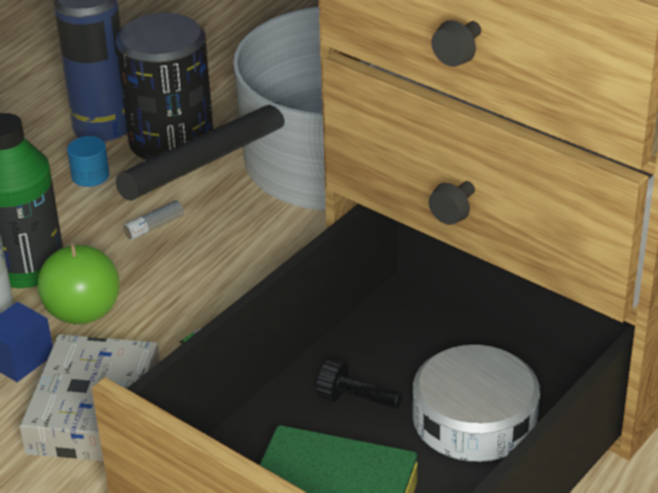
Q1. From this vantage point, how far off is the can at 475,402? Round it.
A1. Approximately 106 cm

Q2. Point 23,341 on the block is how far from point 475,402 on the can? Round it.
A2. Approximately 33 cm

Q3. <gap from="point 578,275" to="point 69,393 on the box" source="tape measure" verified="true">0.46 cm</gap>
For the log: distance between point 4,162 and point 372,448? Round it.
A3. Approximately 36 cm

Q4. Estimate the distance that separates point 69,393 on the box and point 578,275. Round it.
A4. That 0.46 cm doesn't fit this picture. I'd estimate 36 cm.

